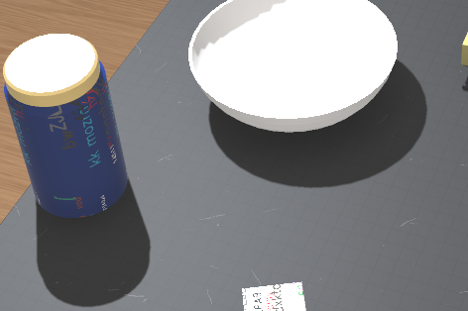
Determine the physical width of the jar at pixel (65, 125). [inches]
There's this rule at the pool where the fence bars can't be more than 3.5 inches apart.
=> 3
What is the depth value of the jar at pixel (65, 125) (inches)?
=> 35.1
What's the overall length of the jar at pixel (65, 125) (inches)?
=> 6.1
